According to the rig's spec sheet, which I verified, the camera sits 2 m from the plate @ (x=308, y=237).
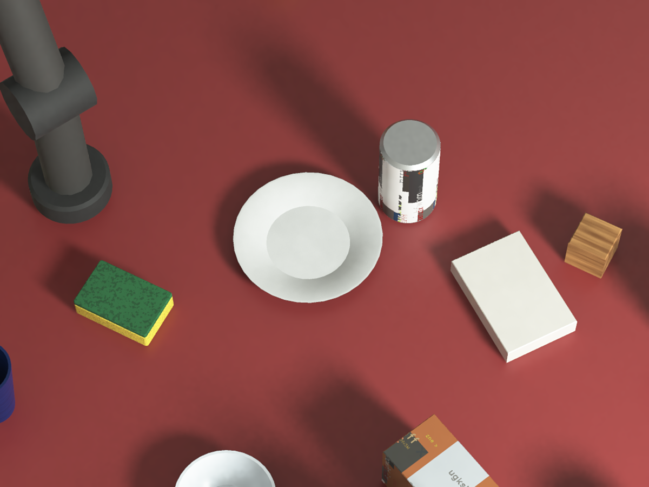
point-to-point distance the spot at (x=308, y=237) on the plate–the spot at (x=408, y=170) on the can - 0.15 m.
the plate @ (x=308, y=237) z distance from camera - 2 m.
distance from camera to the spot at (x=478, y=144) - 2.06 m.
